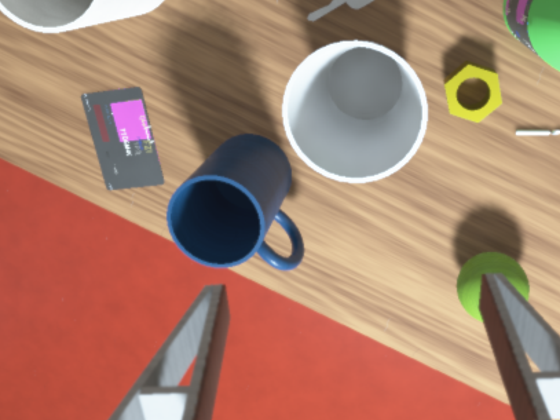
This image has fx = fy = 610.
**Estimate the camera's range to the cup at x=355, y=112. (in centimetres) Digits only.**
47.3

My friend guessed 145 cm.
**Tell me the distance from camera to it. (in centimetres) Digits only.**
47.3

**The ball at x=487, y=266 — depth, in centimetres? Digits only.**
46.3

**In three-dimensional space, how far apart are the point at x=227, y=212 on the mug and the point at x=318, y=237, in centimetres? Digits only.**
8.1

